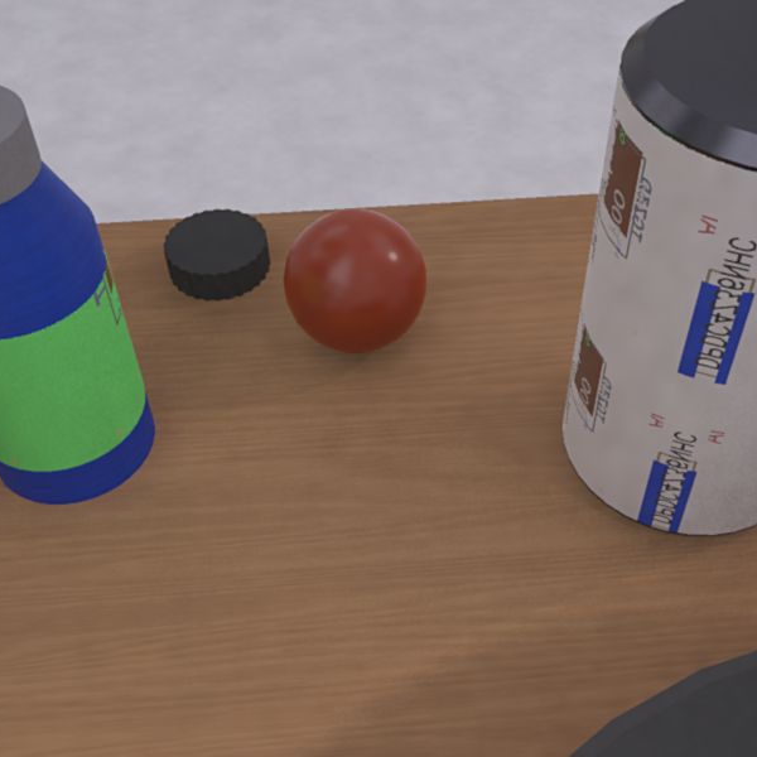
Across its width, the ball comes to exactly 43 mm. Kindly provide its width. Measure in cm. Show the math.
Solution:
True span ≈ 4.3 cm (your figure)
So the width is 4.3 cm.
